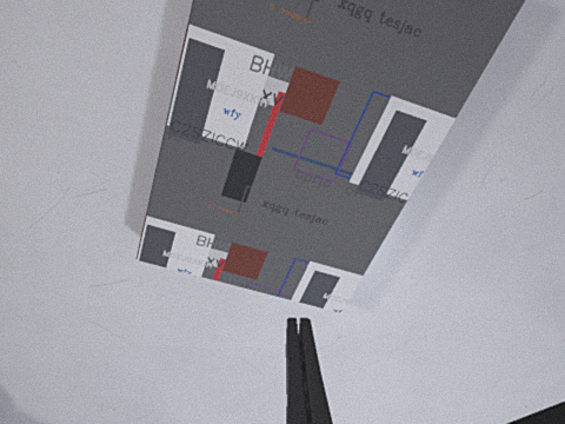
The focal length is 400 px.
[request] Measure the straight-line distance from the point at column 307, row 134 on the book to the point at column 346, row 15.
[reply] That's roughly 56 millimetres.
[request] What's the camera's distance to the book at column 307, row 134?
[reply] About 205 millimetres.
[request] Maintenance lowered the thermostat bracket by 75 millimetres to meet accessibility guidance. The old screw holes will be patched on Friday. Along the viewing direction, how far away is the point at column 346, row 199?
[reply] The depth is 225 millimetres.
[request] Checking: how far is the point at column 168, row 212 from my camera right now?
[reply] Around 224 millimetres.
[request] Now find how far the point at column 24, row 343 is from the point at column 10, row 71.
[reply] It comes to 212 millimetres.
